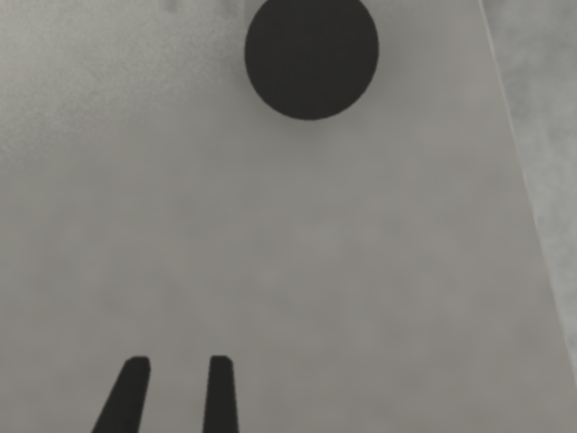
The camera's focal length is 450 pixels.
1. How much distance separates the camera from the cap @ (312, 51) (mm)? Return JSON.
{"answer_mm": 157}
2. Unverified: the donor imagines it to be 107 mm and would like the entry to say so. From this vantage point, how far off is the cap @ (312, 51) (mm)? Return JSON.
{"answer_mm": 157}
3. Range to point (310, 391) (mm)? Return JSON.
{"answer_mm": 234}
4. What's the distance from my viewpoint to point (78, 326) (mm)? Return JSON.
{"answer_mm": 222}
